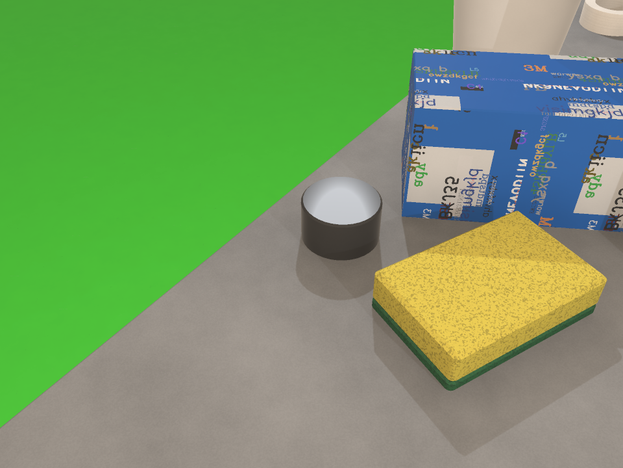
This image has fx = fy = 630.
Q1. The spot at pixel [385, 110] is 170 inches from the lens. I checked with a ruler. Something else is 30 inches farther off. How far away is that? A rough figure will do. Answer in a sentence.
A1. It works out to 200 inches.

